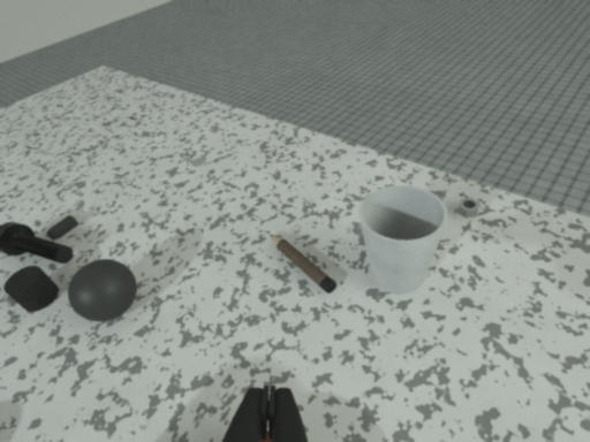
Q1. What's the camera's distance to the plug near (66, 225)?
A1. About 45.2 cm.

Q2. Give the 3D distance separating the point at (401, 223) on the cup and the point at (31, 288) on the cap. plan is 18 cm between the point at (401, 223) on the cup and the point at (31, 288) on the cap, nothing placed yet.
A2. About 35.5 cm.

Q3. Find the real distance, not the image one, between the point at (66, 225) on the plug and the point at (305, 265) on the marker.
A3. About 30.6 cm.

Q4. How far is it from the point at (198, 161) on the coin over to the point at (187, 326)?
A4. About 26.9 cm.

